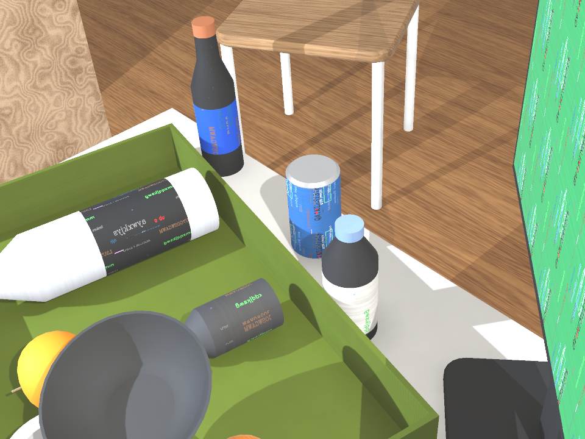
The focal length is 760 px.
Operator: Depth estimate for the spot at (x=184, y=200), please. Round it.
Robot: Roughly 95 cm.
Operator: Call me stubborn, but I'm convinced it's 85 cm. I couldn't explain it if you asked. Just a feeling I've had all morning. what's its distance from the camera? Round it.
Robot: It's 95 cm away.
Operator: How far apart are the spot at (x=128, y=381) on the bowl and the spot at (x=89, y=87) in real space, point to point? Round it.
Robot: About 88 cm.
